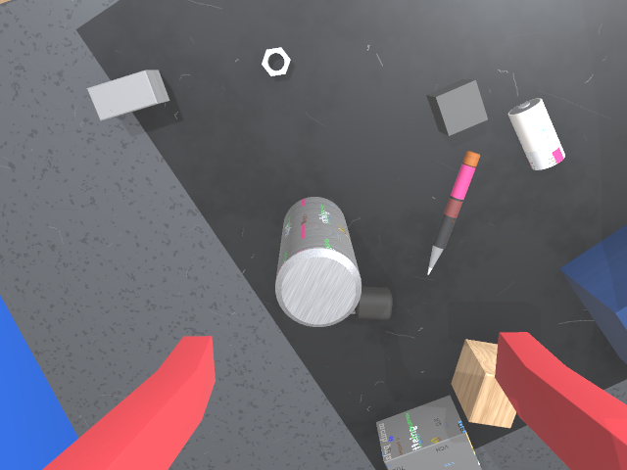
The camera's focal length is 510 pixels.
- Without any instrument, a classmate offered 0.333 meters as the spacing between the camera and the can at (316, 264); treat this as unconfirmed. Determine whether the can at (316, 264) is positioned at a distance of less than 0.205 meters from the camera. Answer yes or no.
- no
